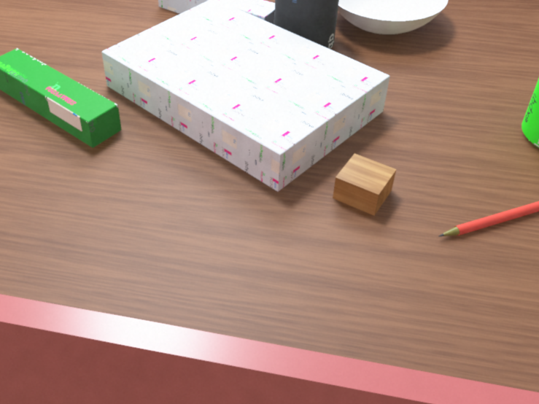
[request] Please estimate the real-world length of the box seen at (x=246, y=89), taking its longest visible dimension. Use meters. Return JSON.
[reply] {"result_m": 0.3}
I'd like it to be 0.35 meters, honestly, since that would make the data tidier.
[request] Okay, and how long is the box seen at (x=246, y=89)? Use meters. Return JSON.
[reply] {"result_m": 0.3}
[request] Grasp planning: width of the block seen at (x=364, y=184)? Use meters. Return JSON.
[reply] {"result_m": 0.051}
